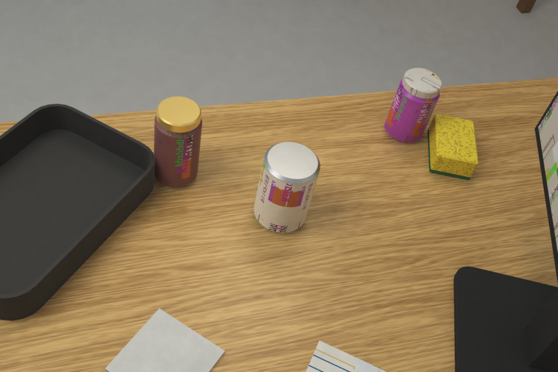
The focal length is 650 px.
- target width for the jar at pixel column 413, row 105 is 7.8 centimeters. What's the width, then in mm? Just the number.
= 62
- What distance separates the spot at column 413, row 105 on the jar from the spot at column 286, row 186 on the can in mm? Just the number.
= 292
